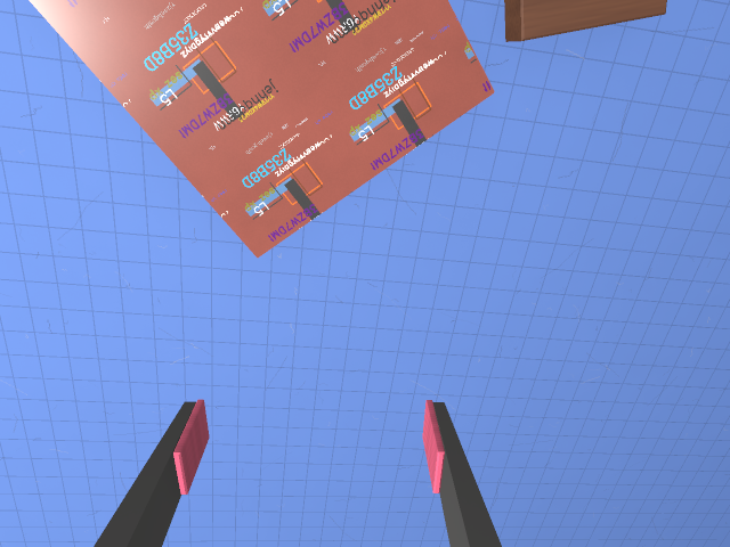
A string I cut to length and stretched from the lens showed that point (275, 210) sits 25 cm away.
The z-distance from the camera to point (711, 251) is 30 cm.
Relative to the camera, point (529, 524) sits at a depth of 41 cm.
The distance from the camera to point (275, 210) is 25 cm.
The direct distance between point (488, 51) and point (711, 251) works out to 20 cm.
